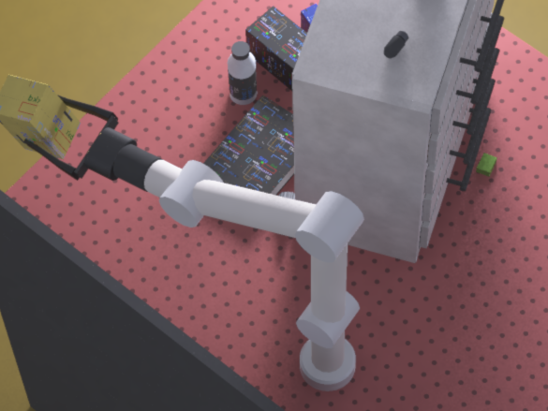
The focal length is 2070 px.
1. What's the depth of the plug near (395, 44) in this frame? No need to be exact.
3 m
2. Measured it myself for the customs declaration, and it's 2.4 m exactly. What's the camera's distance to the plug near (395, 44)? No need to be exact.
2.4 m
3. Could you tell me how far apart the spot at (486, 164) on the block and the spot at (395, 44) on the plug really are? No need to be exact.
0.4 m
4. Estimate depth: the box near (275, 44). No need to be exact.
2.8 m
